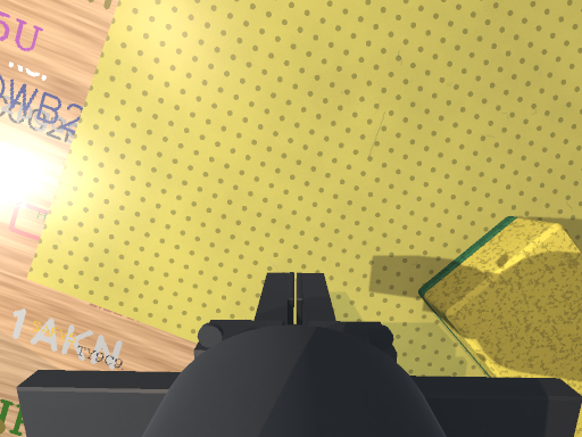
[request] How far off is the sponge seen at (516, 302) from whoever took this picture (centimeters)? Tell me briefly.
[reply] Measured from the camera, the sponge seen at (516, 302) is 14 centimetres away.
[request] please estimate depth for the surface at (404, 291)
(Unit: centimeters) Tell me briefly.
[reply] Relative to the camera, the surface at (404, 291) sits at a depth of 17 centimetres.
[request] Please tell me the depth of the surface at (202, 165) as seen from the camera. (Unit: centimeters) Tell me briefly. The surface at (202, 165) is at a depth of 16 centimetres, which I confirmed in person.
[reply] The range from the camera to the surface at (202, 165) is 16 centimetres.
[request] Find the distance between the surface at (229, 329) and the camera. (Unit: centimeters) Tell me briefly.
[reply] Along the camera's viewing axis, the surface at (229, 329) is 7 centimetres out.
